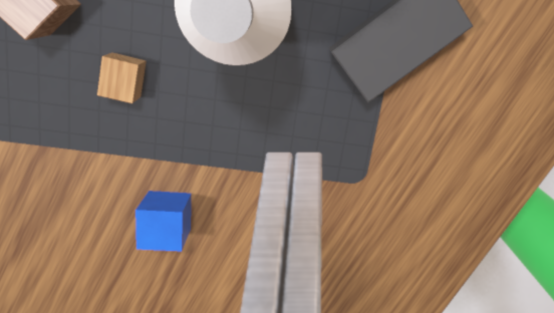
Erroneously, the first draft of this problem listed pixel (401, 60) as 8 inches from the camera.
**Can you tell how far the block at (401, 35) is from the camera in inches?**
around 14.5 inches

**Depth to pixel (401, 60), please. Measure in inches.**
around 14.8 inches

